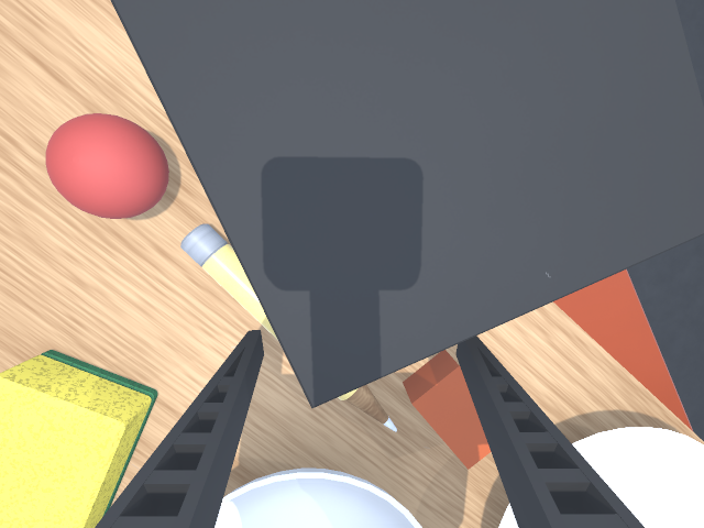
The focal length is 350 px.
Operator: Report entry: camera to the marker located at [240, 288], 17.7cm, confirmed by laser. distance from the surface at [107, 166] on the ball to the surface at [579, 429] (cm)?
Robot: The surface at [107, 166] on the ball and the surface at [579, 429] are 28.9cm apart.
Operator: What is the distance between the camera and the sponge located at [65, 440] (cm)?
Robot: The range from the camera to the sponge located at [65, 440] is 16.4cm.
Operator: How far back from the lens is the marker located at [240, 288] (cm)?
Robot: In camera coordinates, the marker located at [240, 288] has a depth of 17.7cm.
